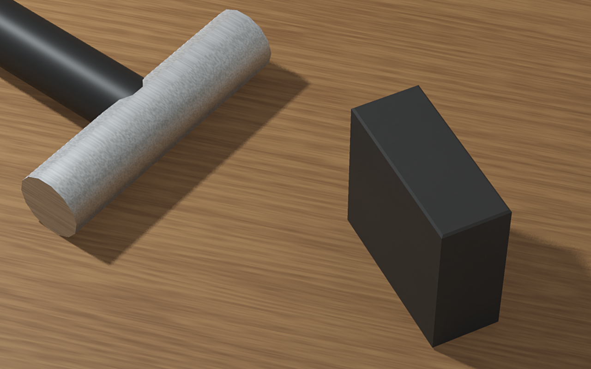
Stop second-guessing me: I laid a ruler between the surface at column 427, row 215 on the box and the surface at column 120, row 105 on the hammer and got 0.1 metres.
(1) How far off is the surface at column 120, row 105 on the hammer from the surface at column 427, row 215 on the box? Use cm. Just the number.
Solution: 10
